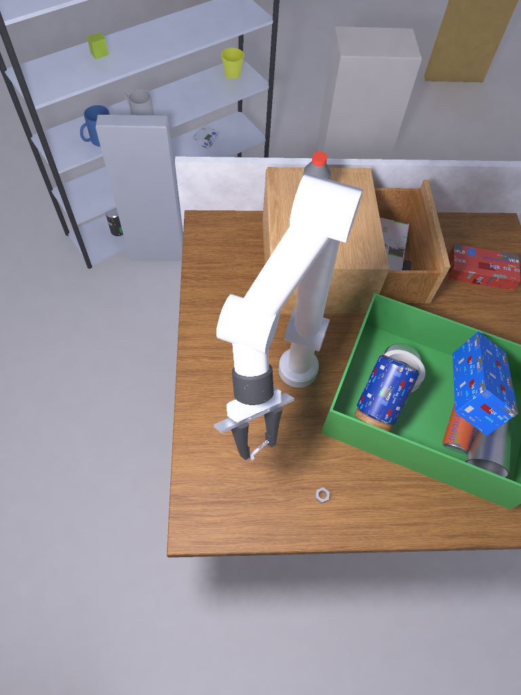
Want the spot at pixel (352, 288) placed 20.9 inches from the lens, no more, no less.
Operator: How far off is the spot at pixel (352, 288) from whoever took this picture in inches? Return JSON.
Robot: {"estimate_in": 47.6}
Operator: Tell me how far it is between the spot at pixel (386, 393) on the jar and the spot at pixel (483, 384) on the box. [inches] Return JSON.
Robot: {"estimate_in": 6.9}
